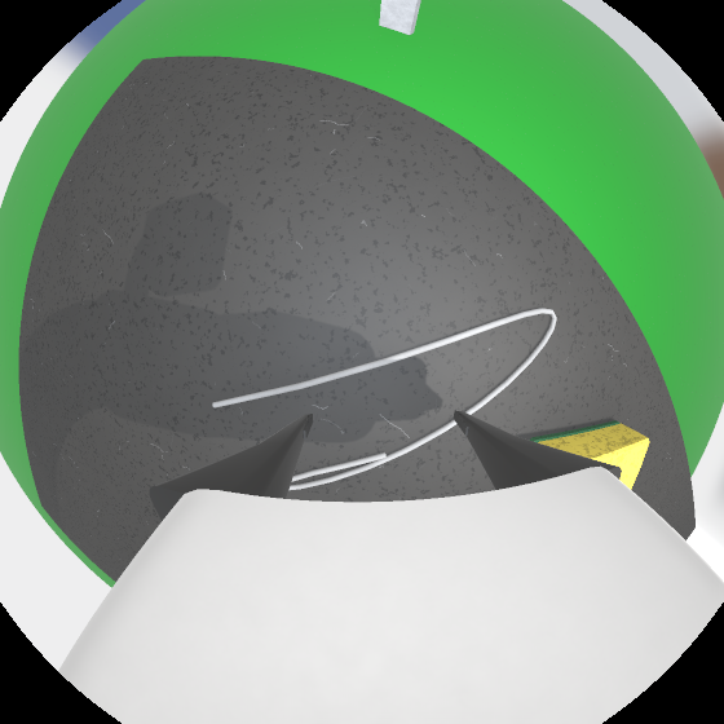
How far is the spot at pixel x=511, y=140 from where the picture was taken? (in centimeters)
76.4 cm.

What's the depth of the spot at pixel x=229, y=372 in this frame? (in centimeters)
13.5 cm.

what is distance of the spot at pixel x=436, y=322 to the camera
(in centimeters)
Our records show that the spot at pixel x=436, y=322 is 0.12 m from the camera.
12 cm.

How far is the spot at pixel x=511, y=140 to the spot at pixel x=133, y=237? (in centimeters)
123.8 cm.

